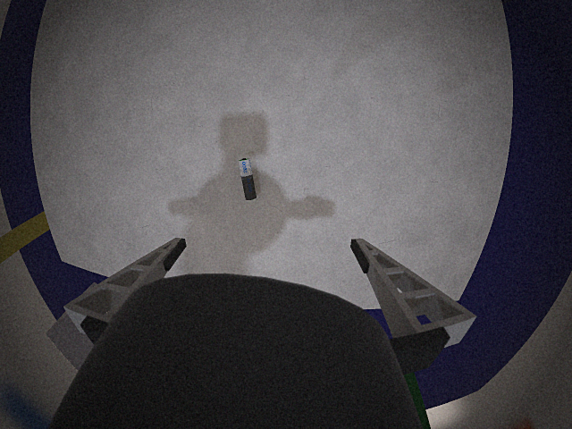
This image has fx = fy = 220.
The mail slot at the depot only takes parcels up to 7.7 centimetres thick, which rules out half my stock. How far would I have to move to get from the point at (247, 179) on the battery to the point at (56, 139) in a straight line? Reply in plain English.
The distance from the point at (247, 179) on the battery to the point at (56, 139) is 42.8 centimetres.
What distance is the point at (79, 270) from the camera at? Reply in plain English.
The camera depth at the point at (79, 270) is 161 centimetres.
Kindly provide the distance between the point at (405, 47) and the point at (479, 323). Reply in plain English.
Straight-line distance, the point at (405, 47) to the point at (479, 323): 270.4 centimetres.
